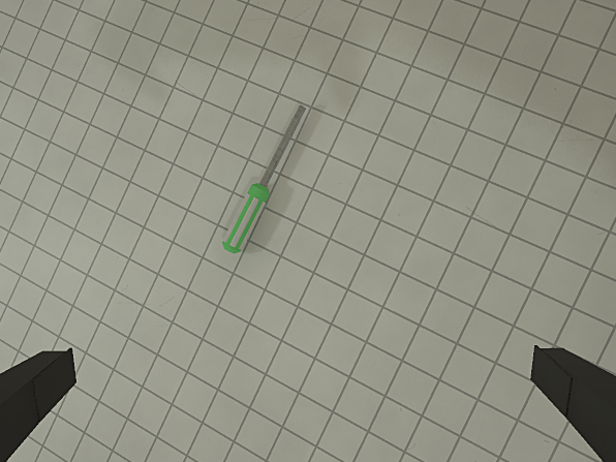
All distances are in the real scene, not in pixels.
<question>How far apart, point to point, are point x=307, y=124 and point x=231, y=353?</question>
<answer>0.178 meters.</answer>
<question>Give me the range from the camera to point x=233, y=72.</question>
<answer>0.342 meters.</answer>
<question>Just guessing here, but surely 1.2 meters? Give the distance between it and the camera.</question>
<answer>0.342 meters.</answer>
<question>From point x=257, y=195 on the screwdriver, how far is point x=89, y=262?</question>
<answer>0.151 meters.</answer>
